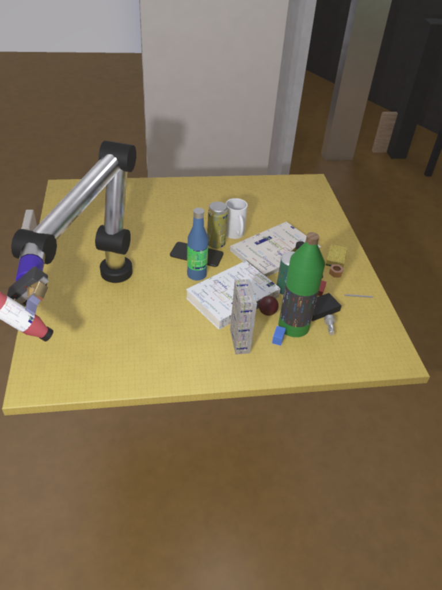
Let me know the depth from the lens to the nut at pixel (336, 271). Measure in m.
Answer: Approx. 1.63 meters.
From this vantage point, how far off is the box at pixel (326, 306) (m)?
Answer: Approx. 1.51 meters.
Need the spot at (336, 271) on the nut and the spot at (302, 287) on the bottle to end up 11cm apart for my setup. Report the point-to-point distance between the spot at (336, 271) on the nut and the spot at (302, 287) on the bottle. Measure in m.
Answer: Approx. 0.35 meters.
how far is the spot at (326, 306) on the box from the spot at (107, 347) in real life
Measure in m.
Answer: Approx. 0.62 meters.
